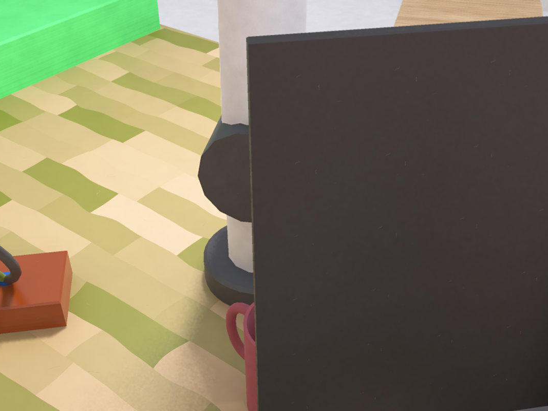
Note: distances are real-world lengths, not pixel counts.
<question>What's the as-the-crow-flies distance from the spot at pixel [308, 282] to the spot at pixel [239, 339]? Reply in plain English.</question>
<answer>About 254 millimeters, straight-line.</answer>
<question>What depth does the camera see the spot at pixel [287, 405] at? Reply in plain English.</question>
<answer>About 501 millimeters from the camera.</answer>
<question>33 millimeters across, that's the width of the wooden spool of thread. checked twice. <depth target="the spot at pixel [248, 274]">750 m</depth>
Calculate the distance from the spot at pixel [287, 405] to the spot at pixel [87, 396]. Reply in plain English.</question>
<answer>It comes to 252 millimeters.</answer>
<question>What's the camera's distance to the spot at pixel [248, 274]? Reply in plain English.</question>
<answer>That 750 m doesn't fit this picture. I'd estimate 750 millimeters.</answer>
